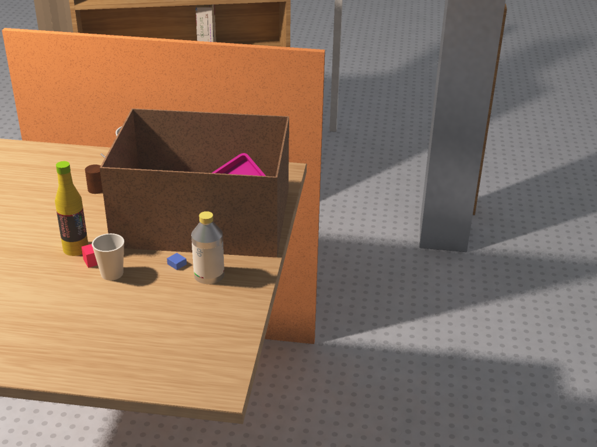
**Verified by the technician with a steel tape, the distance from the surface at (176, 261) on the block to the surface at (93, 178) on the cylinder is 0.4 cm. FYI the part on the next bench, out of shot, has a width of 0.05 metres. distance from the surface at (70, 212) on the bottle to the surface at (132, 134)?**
0.32 metres

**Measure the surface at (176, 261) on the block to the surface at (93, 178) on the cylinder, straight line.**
Roughly 0.4 metres. The 0.4 cm figure must have the wrong number or unit.

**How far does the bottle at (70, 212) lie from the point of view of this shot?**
1.97 metres

